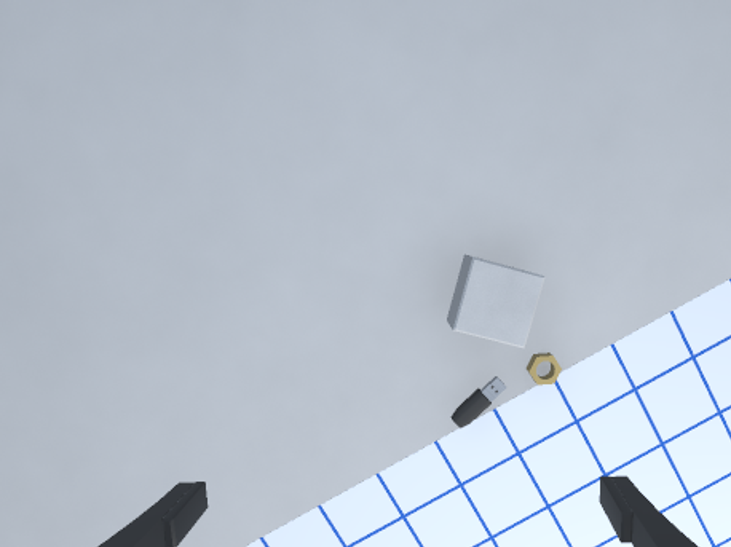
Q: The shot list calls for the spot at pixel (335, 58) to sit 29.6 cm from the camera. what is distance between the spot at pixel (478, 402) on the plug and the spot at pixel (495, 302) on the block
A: 6.5 cm
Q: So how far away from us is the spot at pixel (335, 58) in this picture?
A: 31.6 cm
